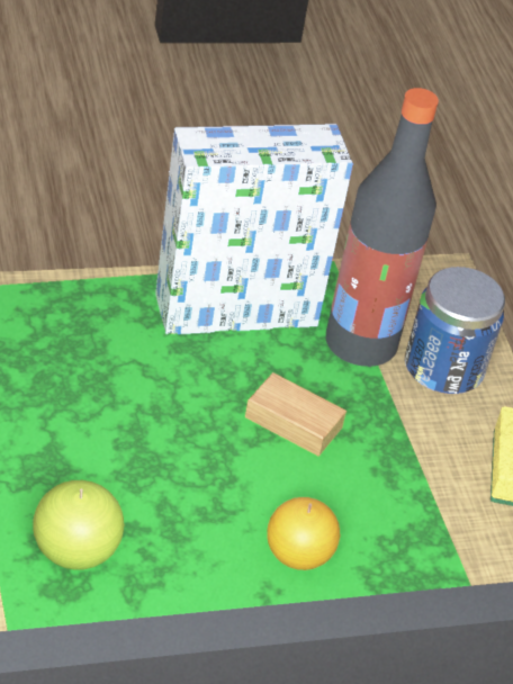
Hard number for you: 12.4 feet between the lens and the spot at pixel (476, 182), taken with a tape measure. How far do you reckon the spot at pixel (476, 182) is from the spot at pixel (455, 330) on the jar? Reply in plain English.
I get 6.3 feet.
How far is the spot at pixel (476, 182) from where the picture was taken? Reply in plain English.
Using the given value, 12.4 feet.
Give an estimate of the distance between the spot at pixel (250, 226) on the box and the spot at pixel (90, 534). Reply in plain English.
I get 1.5 feet.
